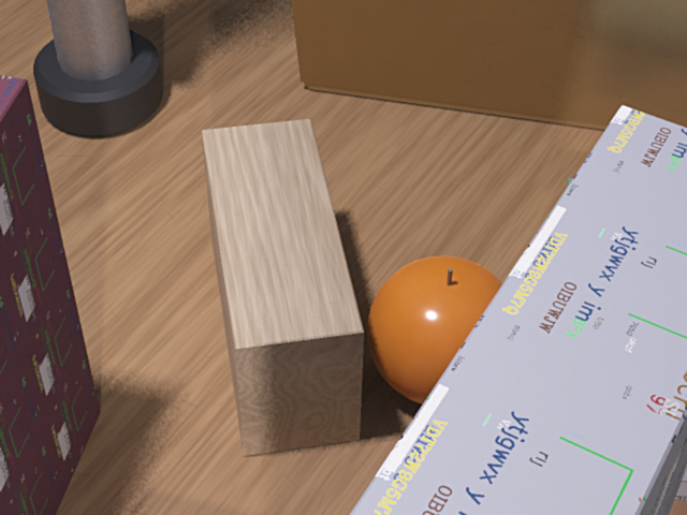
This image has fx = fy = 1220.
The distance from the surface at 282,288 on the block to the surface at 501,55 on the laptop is 25 centimetres.
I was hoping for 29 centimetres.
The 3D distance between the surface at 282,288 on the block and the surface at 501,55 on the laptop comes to 25 centimetres.
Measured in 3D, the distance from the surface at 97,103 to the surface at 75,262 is 11 centimetres.
